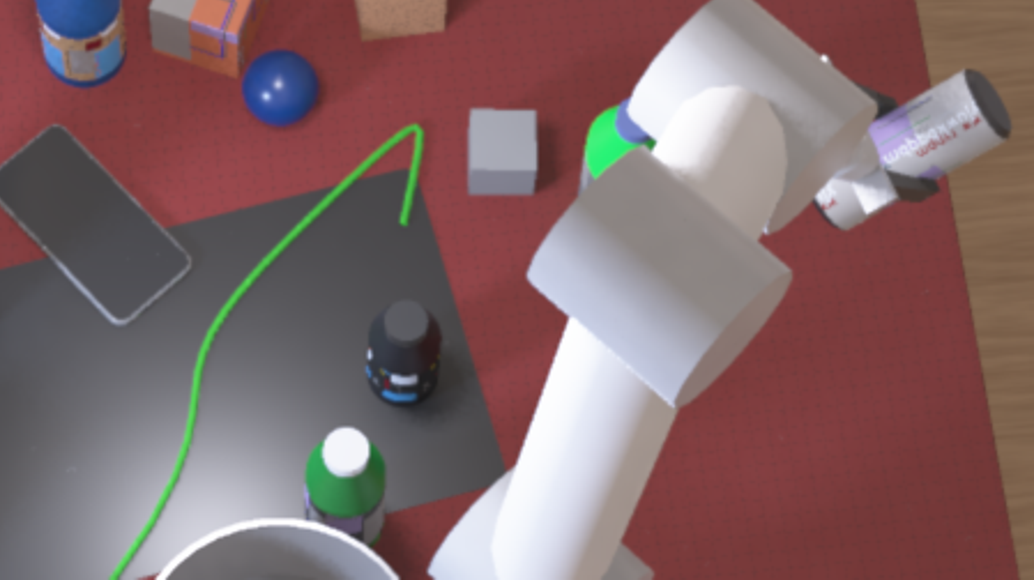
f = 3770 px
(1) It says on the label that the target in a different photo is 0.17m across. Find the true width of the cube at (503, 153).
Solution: The physical width of the cube at (503, 153) comes out to 0.05m.
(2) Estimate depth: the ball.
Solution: The z-distance from the camera to the ball is 2.75m.
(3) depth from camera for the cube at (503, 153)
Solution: Relative to the camera, the cube at (503, 153) sits at a depth of 2.74m.
